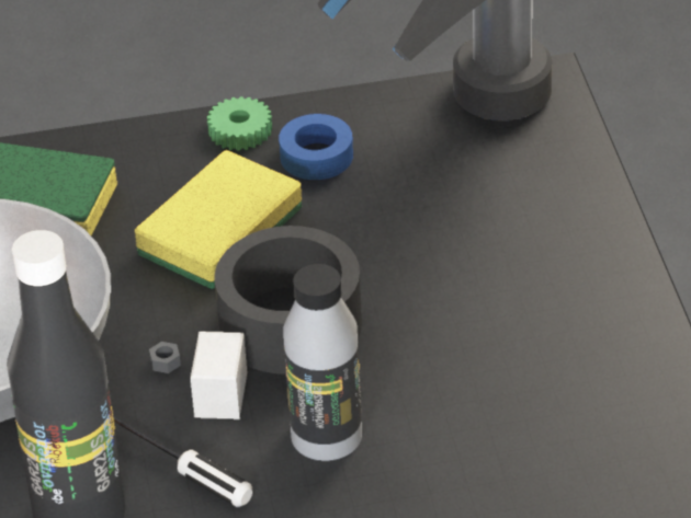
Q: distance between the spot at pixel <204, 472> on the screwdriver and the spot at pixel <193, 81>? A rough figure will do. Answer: 189 cm
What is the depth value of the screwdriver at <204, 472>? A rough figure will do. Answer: 168 cm
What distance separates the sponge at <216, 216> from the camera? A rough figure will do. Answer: 186 cm
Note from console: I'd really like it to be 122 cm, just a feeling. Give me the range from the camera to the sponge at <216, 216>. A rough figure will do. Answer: 186 cm
